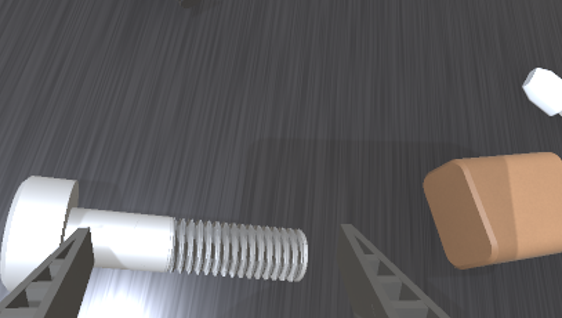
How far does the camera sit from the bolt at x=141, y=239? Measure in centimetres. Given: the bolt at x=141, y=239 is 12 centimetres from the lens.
12 centimetres

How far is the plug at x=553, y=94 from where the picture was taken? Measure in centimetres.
Around 22.3 centimetres

